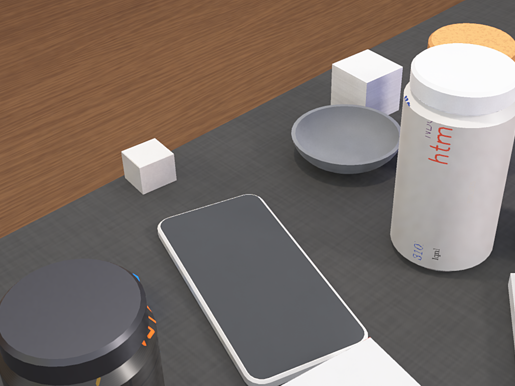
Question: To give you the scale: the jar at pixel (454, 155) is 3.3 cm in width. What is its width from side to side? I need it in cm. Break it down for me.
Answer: Actual size = 3.3 cm (your figure)
No estimate is needed, so the answer is 3.3 cm.
